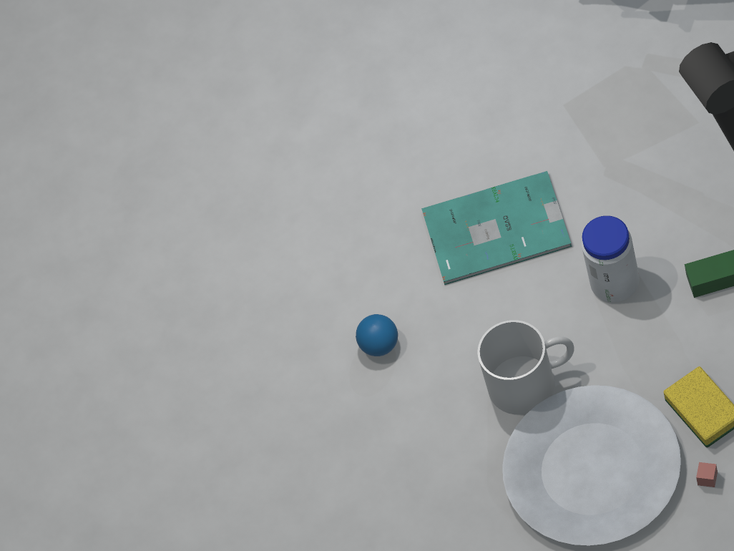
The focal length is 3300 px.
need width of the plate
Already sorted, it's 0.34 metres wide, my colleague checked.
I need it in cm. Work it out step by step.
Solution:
Actual size = 34.0 cm (your figure)
There's nothing to calculate: the width is 34.0 cm.
